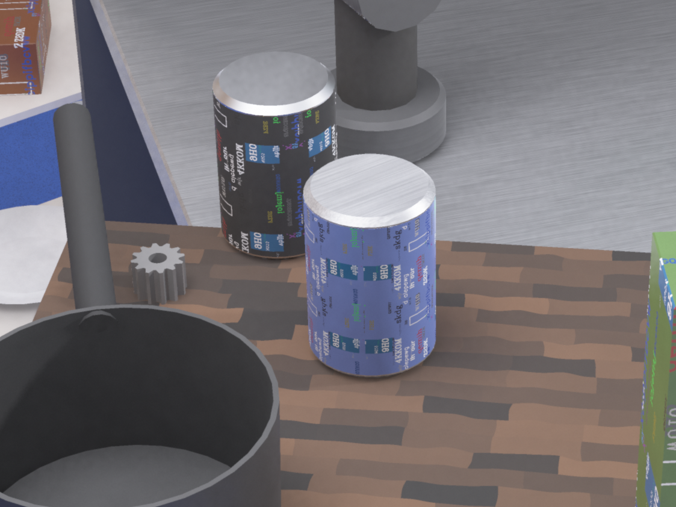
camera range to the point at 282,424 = 1.27 metres
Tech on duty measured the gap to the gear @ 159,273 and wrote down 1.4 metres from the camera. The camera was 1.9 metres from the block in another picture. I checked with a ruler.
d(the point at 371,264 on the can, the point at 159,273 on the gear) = 0.17 metres
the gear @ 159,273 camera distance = 1.4 metres
